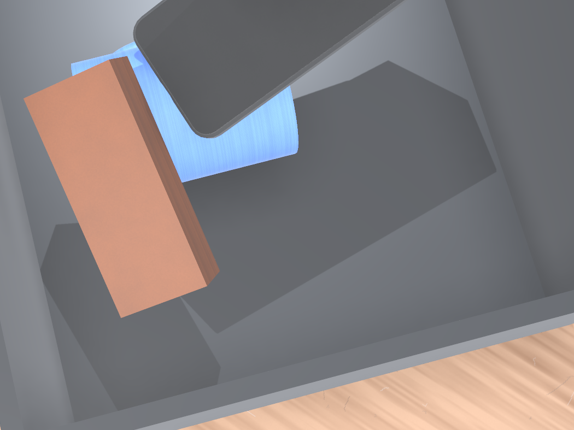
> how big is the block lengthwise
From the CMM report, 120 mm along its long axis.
120 mm end to end.
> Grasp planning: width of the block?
55 mm wide.
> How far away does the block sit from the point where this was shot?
The camera is 502 mm from the block.
